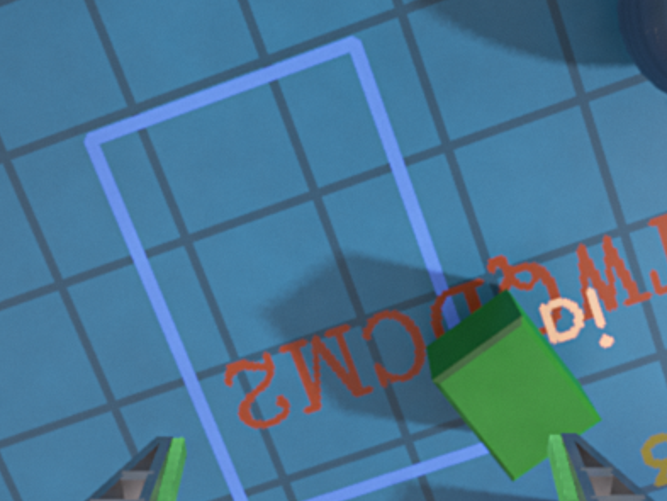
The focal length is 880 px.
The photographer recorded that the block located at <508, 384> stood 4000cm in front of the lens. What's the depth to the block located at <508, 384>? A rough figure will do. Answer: It looks closer to 24cm, so I'd double-check that 4000cm.
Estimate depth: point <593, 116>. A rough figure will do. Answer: 25cm.
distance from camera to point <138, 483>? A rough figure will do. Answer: 16cm.
